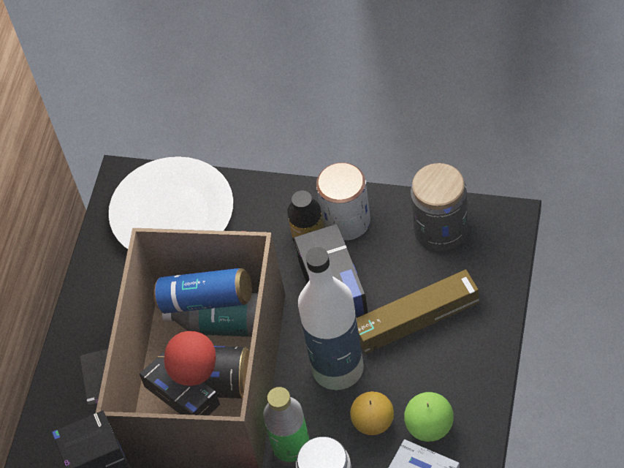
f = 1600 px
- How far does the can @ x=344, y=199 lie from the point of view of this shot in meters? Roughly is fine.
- 2.4 metres
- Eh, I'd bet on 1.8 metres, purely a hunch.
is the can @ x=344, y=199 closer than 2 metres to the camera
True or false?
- false
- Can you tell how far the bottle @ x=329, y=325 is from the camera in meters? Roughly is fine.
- 2.2 metres
